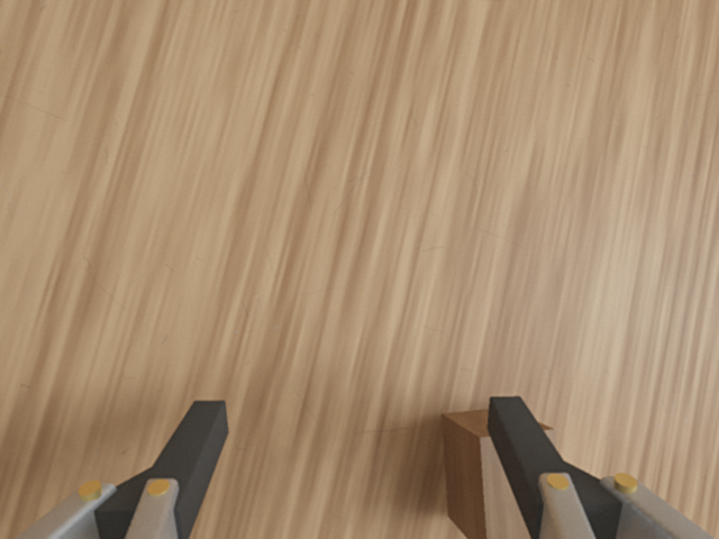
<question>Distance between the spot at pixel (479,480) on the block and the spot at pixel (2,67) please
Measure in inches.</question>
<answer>Looks like 8 inches.</answer>
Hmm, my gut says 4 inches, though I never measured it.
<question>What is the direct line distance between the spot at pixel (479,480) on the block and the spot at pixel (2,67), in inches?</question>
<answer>That's roughly 8 inches.</answer>
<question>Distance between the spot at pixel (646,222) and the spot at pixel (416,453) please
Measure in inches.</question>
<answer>Straight line: 5 inches.</answer>
